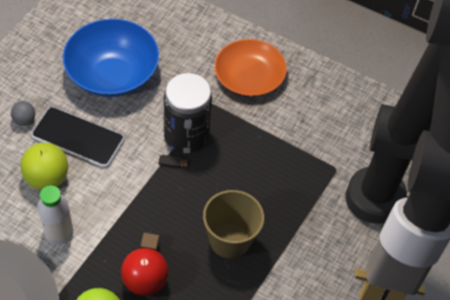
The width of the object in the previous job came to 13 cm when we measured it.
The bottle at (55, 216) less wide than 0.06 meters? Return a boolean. True
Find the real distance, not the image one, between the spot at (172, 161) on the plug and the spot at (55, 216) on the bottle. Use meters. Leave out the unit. 0.25
